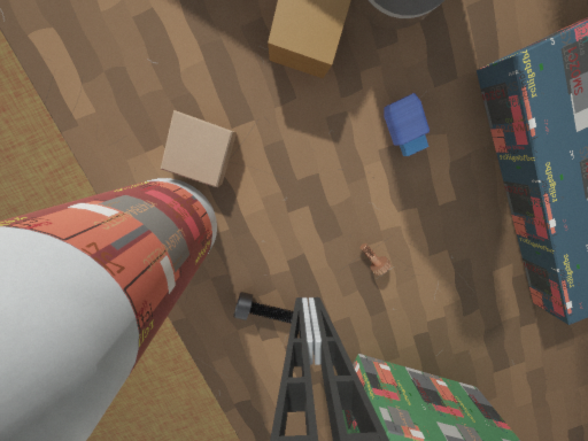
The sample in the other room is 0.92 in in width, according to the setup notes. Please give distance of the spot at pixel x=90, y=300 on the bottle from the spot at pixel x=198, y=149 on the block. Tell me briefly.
That's roughly 4.4 in.
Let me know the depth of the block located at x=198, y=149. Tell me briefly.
The camera is 6.4 in from the block located at x=198, y=149.
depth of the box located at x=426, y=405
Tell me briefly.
Its depth is about 7.9 in.
